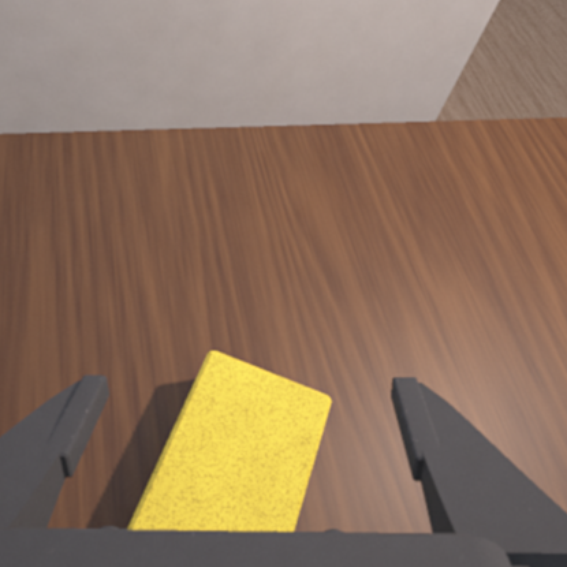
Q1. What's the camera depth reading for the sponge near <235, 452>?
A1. 24.6 centimetres

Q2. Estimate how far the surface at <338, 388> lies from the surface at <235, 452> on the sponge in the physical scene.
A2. 8.2 centimetres

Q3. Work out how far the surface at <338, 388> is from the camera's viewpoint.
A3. 30.8 centimetres

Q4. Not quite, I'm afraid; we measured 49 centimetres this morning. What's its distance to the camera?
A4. 49 centimetres

